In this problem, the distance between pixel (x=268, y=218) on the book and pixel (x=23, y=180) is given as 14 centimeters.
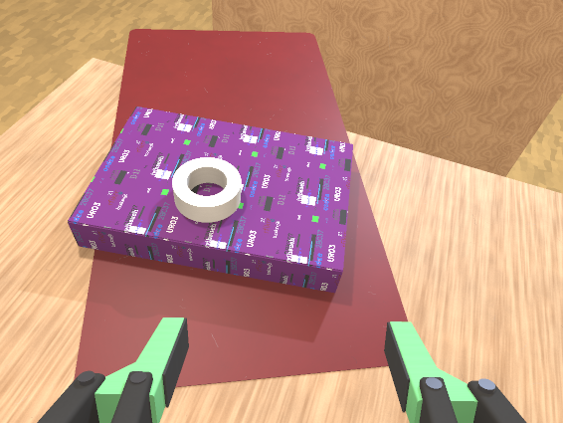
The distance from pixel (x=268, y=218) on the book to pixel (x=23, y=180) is 14 centimeters.
